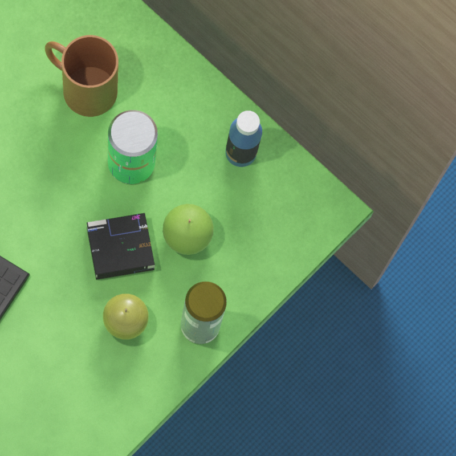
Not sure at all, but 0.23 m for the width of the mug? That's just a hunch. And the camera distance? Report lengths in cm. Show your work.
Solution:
True size ≈ 8.6 cm
Endpoints: (62, 83), (118, 60)
Apparent size = √((118 − 62)² + (83 − 60)²) = 61 px
Focal length ≈ 1650 px
Depth = focal length × true size ÷ apparent size = 1650 × 8.6 ÷ 61 = 232.6 cm
